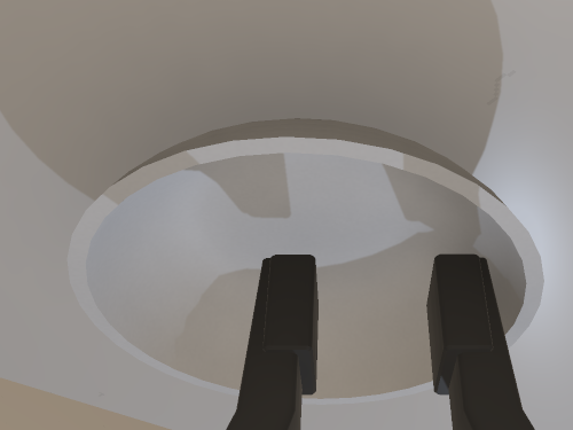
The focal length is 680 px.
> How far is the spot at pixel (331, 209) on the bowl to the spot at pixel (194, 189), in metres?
0.026 metres
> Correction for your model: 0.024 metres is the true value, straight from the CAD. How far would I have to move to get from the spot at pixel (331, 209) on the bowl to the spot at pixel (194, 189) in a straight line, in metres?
0.024 metres
